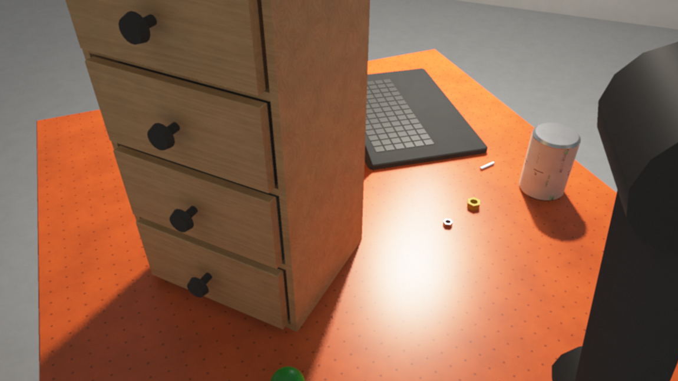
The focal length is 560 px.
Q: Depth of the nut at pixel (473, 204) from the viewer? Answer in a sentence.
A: I'd estimate 89.9 centimetres.
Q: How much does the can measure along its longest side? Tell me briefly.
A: Maybe 12.6 centimetres.
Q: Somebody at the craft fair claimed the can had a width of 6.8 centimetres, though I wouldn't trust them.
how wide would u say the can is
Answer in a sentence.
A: I'd say 7.1 centimetres.
